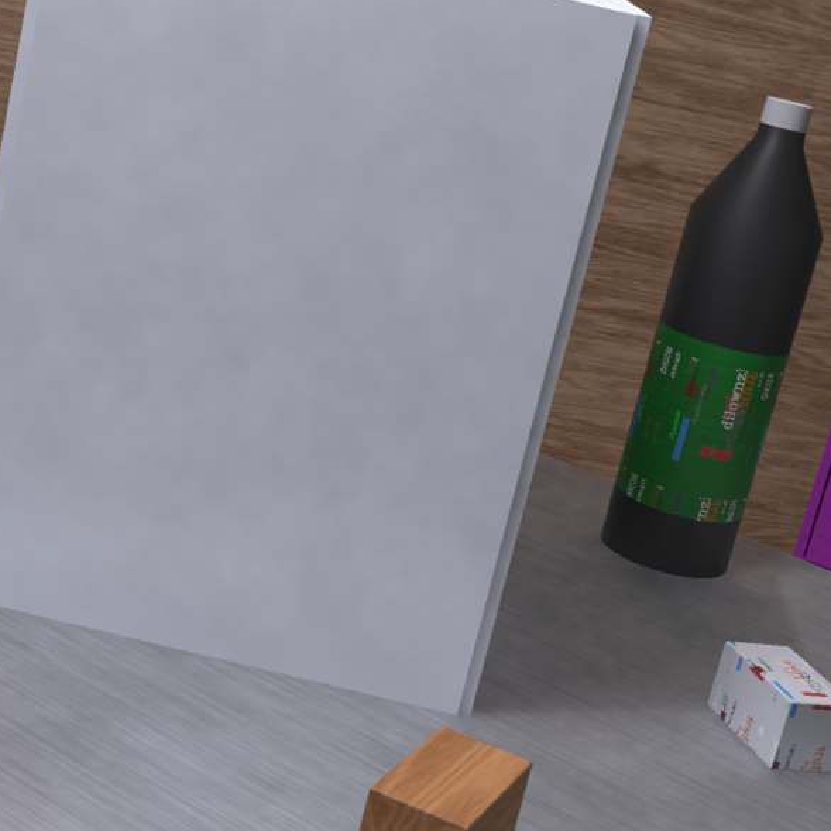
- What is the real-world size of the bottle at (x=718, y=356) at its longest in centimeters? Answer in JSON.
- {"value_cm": 31.2}
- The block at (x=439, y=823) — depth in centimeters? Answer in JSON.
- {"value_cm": 68.5}
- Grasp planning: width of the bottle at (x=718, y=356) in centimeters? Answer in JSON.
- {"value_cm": 8.6}
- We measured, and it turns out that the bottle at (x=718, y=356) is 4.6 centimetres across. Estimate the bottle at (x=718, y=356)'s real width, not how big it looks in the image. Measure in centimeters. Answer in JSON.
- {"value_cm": 4.6}
